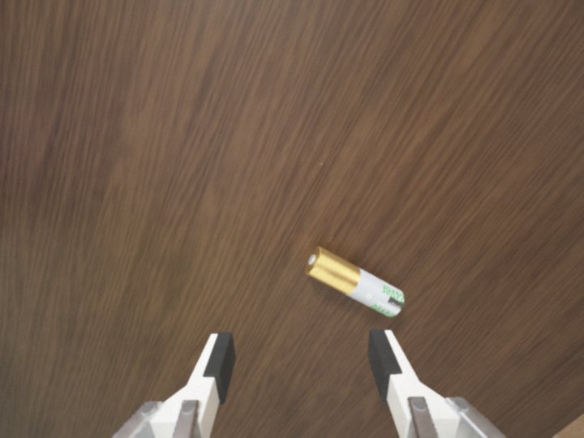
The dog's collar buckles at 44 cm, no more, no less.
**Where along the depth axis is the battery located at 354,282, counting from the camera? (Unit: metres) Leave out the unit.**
0.171

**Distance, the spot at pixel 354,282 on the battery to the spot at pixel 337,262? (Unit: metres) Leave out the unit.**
0.017

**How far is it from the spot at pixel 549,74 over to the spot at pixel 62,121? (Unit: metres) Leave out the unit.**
0.287

